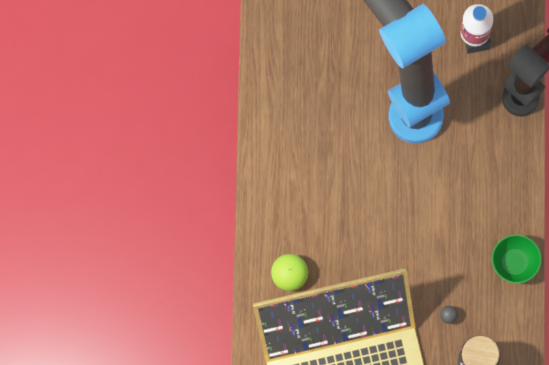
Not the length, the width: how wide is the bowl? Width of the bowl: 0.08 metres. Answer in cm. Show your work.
Actual span = 8.0 cm (your figure)
No estimate is needed, so the answer is 8.0 cm.
